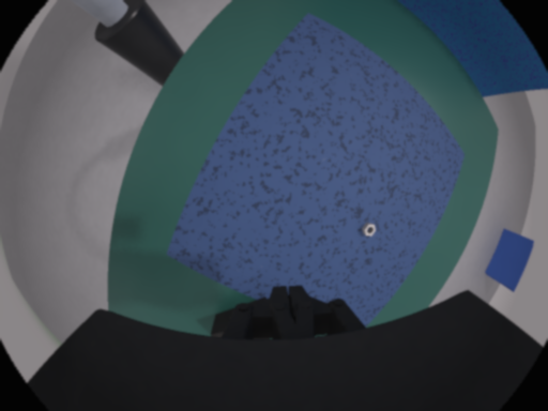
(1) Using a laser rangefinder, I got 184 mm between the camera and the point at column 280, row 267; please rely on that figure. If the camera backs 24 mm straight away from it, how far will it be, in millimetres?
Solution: 208 mm
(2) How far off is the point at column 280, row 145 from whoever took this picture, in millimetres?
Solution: 159 mm
